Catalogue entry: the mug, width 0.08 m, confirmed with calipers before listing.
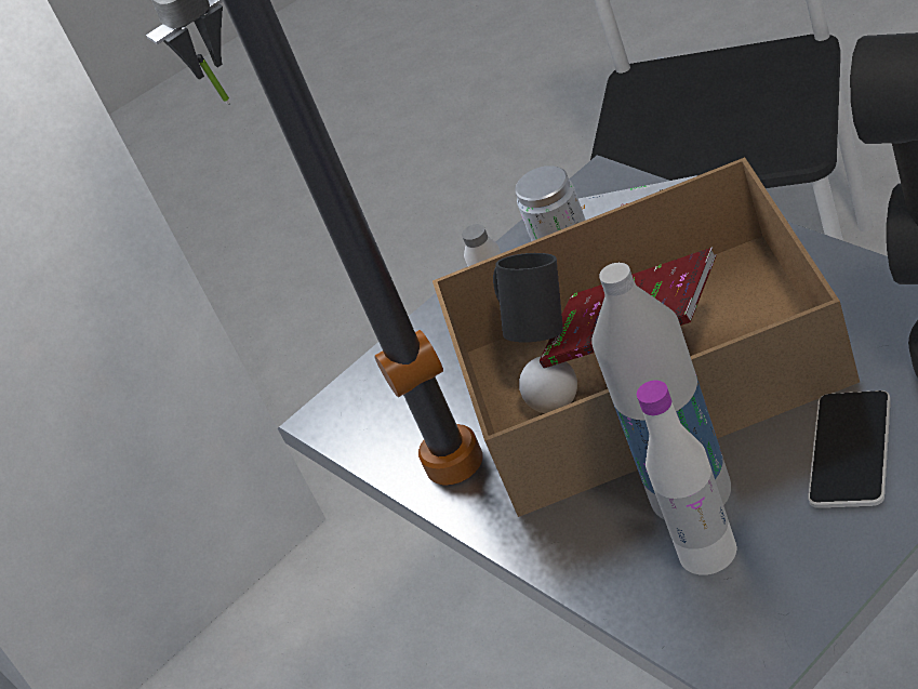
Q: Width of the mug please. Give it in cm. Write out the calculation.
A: Physical size = 8.0 cm (given)
Answer: 8.0 cm
